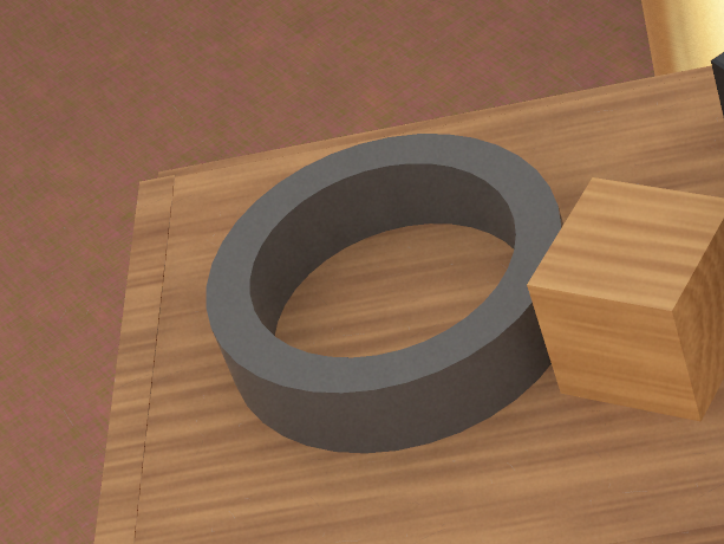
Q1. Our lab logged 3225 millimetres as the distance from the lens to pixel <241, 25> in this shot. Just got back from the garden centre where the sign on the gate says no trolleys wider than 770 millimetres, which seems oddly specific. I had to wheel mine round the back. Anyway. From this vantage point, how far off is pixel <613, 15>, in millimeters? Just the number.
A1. 3044

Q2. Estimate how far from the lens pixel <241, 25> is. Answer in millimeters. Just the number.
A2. 3225

